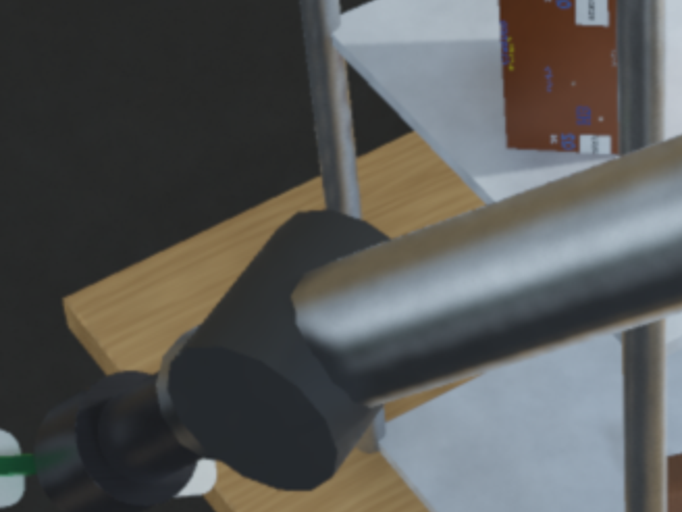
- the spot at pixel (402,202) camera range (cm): 174.4
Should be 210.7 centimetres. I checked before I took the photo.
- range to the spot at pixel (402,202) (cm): 210.7
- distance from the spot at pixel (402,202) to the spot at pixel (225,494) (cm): 32.6
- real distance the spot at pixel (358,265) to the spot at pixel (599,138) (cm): 39.1
